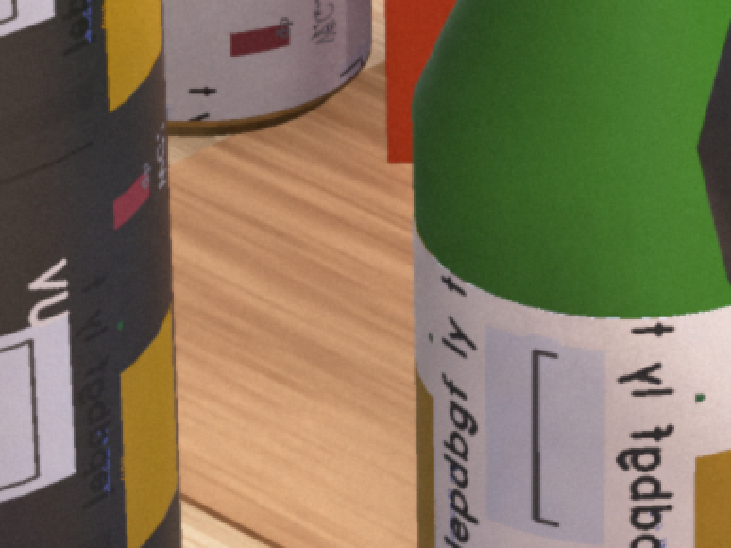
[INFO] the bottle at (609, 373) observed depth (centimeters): 76
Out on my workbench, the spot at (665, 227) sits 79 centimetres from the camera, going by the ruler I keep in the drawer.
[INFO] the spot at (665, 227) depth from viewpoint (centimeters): 79
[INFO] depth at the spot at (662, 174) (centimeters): 79
